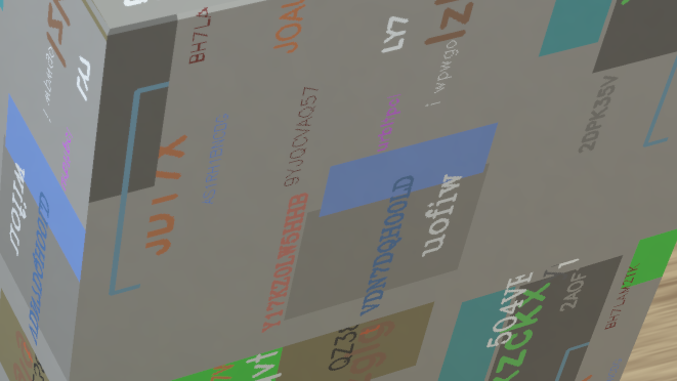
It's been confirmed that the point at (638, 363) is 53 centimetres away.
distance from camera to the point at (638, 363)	53 centimetres
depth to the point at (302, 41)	34 centimetres
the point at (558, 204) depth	41 centimetres
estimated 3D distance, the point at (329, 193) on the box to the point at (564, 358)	10 centimetres
